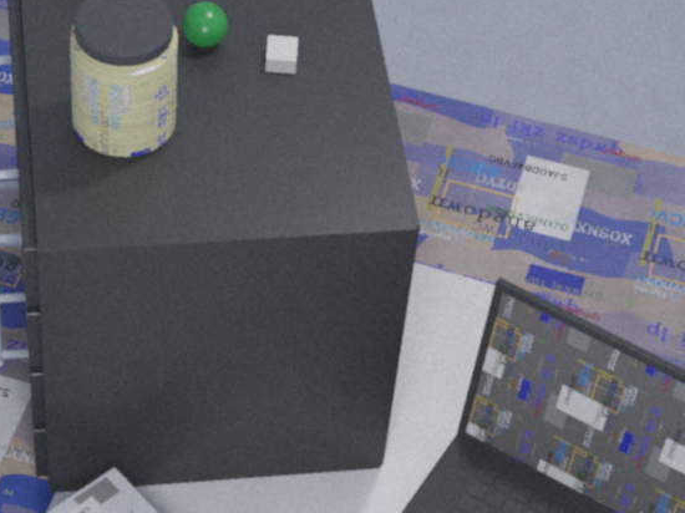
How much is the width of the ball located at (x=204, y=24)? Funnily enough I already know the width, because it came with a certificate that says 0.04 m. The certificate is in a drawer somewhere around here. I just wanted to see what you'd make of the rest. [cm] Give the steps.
True size = 4.0 cm (as stated)
There's nothing to calculate: the width is 4.0 cm.
